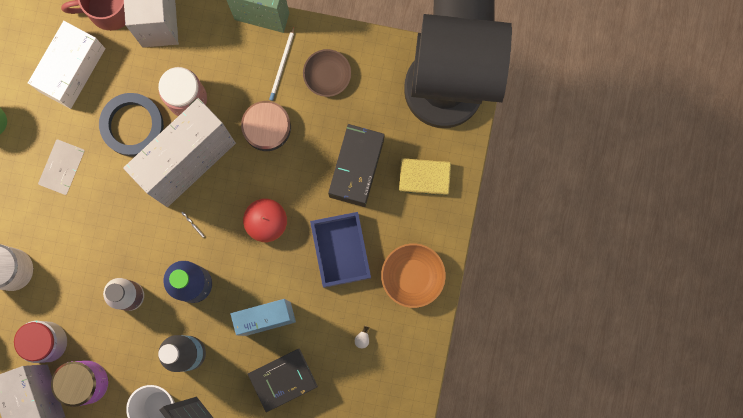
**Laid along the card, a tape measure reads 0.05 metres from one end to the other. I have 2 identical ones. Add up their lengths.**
0.1 metres

